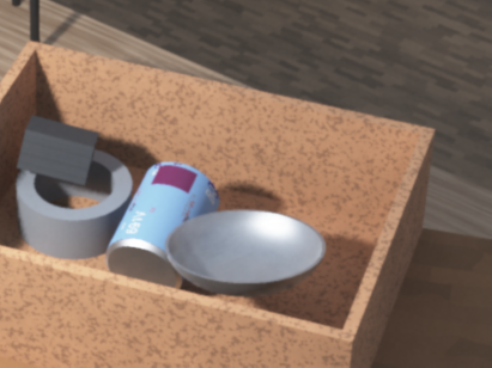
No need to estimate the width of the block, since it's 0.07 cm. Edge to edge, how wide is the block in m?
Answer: I think there's been a mix-up: it looks like 0.07 m, not 0.07 cm.
